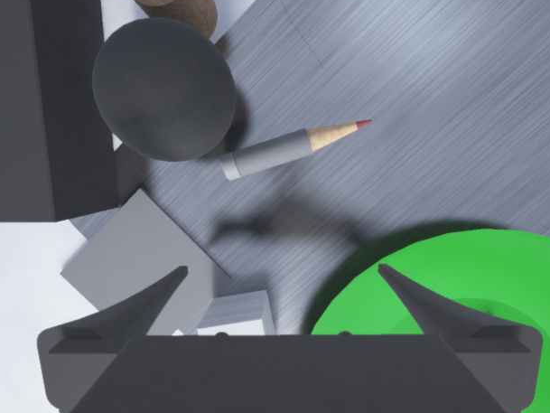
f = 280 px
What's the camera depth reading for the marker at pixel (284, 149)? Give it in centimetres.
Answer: Approximately 16.1 centimeters.
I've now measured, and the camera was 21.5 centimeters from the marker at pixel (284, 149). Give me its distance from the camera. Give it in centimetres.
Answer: 21.5 centimeters.
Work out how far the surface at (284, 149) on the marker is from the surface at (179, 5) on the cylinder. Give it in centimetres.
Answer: Approximately 11.3 centimeters.
